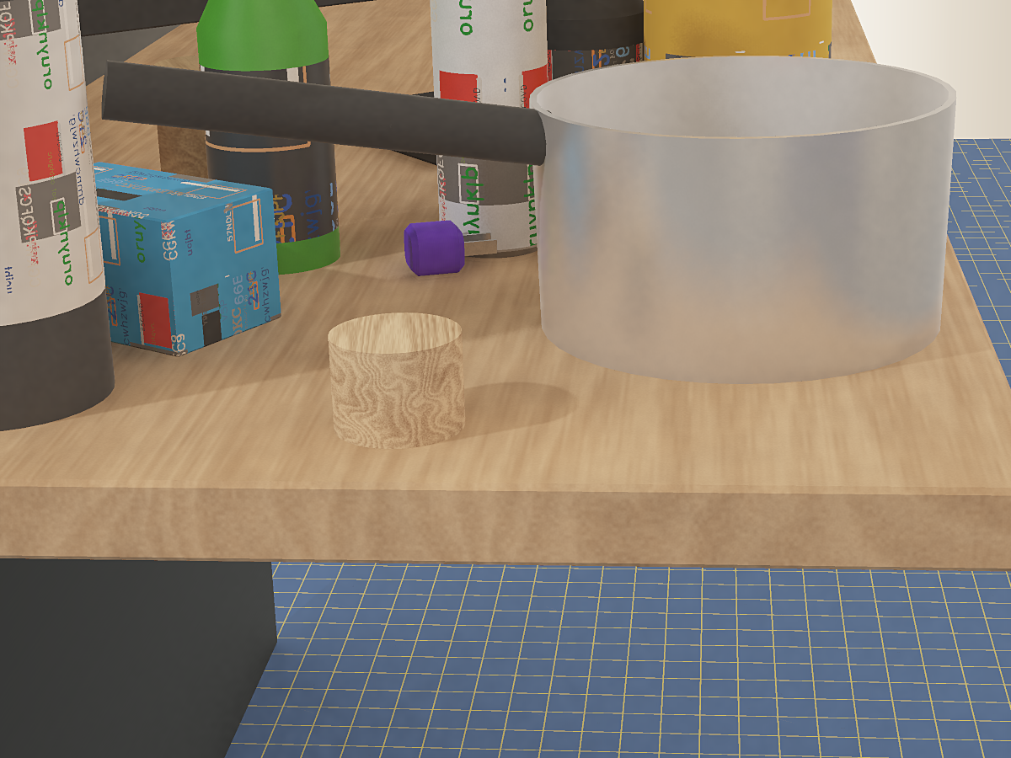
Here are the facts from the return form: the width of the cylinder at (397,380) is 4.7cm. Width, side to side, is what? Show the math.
Real size = 4.7 cm, as given
So the width is 4.7 cm.
